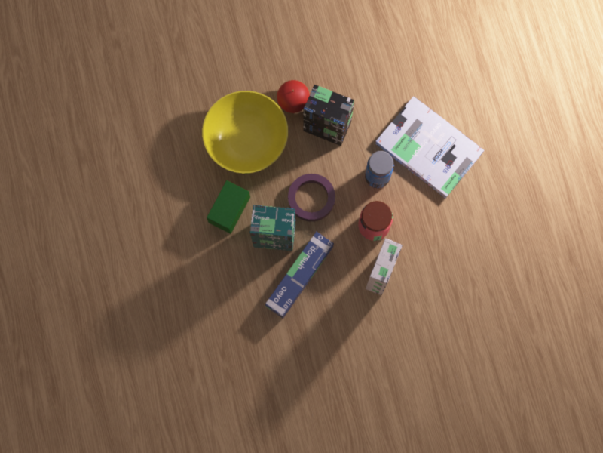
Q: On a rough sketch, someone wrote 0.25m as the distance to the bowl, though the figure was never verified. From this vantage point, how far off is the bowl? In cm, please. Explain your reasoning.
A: True size: about 19.2 cm
Edges: (215, 102), (274, 161)
Size in pixels = sqrt((274 - 215)^2 + (161 - 102)^2) = 83 px
Focal length: about 1060 px
Distance = focal length * true size / size in pixels = 1060 * 19.2 / 83 = 245.2 cm
